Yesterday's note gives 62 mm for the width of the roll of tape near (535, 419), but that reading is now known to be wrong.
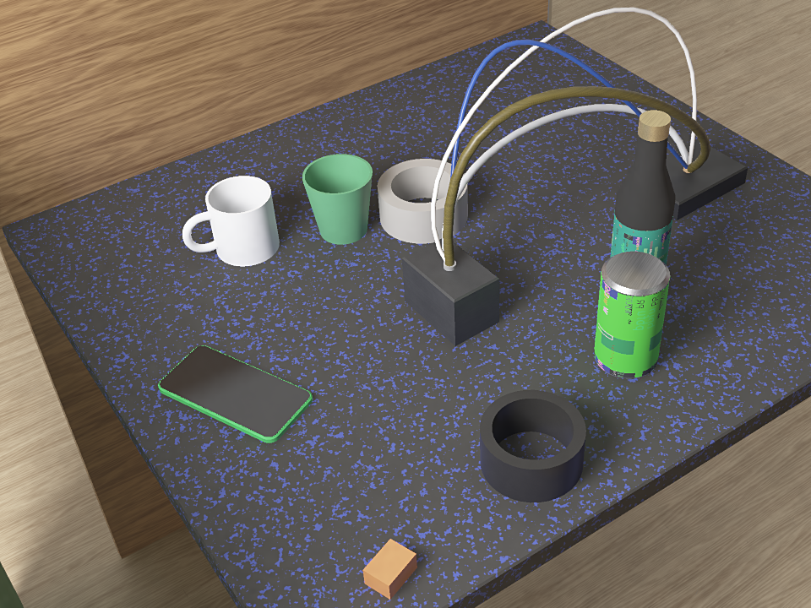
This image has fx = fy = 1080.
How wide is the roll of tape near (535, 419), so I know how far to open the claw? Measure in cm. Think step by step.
Distance: about 99.0 cm
Opposite edges: (480, 446), (584, 446)
Apparent size = 584 - 480 = 104 px
Actual size = distance * apparent size / focal length = 99.0 * 104 / 1080 = 9.5 cm
